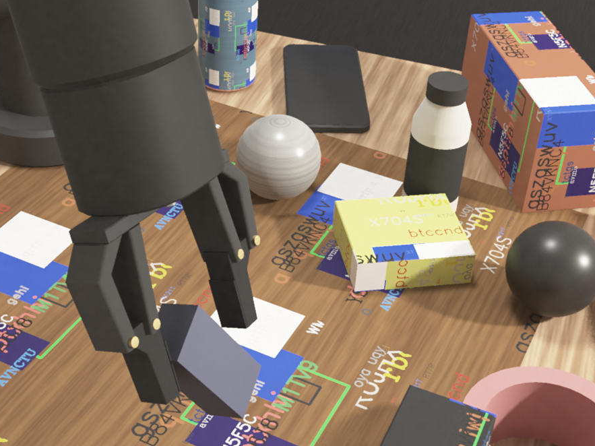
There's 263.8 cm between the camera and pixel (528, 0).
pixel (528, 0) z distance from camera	263.8 cm
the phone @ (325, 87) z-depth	97.5 cm
